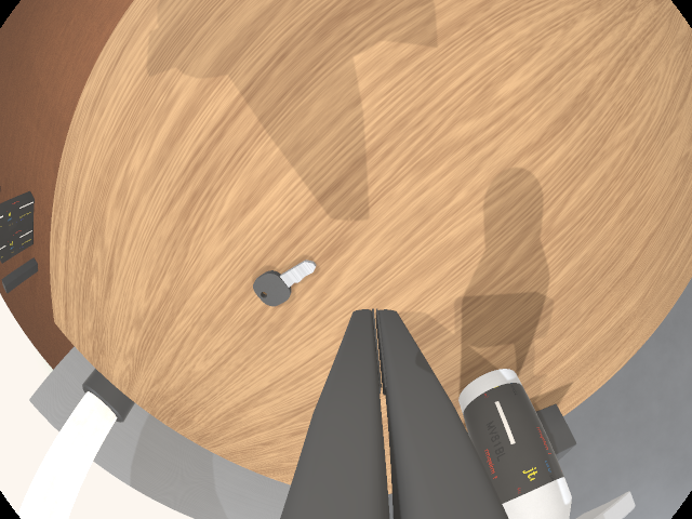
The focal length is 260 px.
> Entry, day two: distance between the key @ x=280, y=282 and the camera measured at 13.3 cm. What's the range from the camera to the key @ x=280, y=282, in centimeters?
That's 13.3 cm.
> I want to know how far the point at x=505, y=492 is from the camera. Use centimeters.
Depth: 8.7 cm.
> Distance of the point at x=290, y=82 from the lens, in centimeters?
The depth is 9.4 cm.
